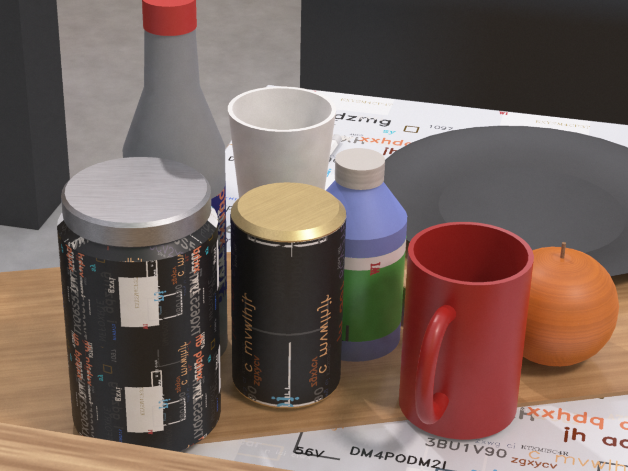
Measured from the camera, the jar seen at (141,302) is 0.73 meters away.
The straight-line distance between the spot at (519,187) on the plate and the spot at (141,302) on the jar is 0.43 meters.
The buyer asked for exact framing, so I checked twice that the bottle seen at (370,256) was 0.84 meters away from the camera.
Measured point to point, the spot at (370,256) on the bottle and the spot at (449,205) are 0.22 meters apart.
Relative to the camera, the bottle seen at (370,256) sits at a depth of 0.84 meters.
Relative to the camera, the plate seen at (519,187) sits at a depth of 1.08 meters.
